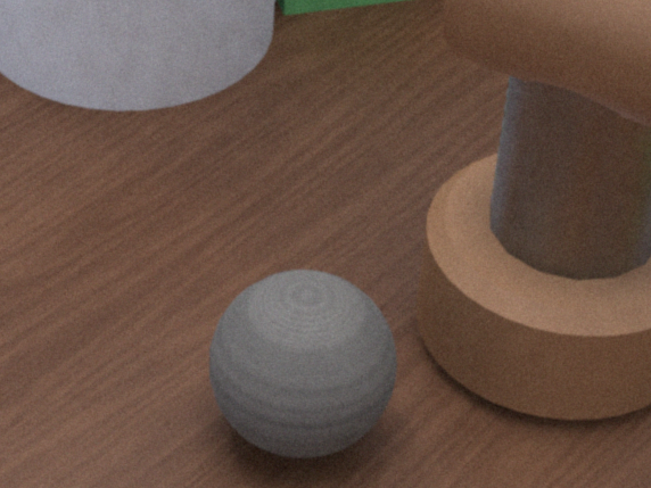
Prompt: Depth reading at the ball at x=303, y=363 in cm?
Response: 41.3

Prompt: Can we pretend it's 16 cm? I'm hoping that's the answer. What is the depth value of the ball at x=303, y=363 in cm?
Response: 41.3

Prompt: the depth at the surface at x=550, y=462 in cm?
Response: 44.5

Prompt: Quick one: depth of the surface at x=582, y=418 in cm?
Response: 45

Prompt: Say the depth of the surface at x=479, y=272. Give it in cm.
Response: 44.1

